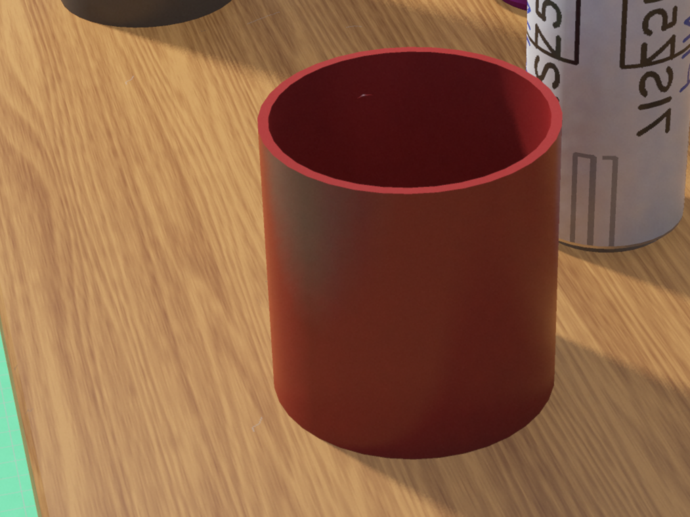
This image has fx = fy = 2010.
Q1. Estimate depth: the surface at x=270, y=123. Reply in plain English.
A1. Roughly 56.4cm from the viewpoint.

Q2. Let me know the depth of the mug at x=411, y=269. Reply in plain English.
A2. That's 53.6cm.

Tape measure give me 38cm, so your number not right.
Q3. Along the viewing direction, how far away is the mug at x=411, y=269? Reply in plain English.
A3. The depth is 38cm.

